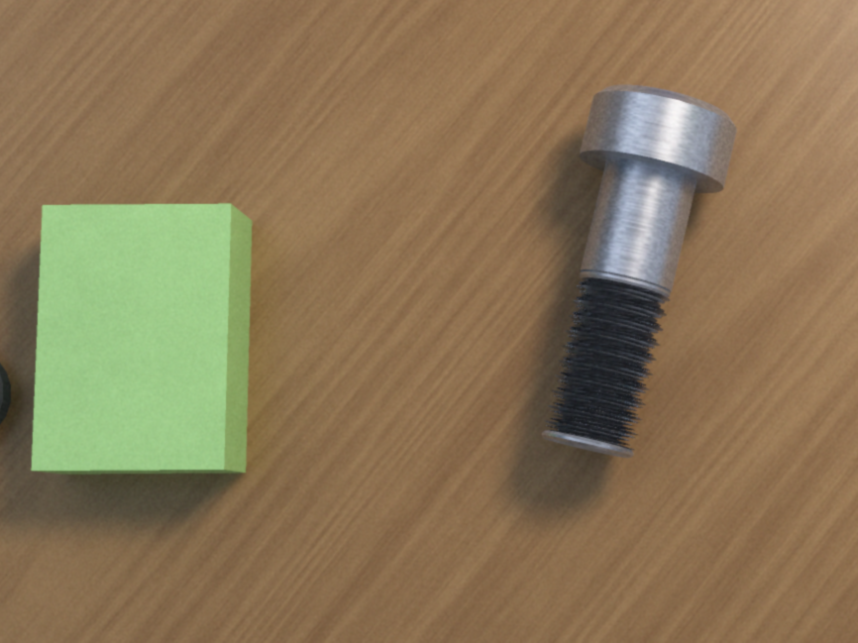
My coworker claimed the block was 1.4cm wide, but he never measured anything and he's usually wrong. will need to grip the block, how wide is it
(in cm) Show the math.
Distance from the camera: about 38.6 cm
Edges: (36, 336), (247, 341)
Size in pixels = sqrt((247 - 36)^2 + (341 - 336)^2) = 211 px
Focal length: about 1870 px
True size = distance from the camera * size in pixels / focal length = 38.6 * 211 / 1870 = 4.4 cm
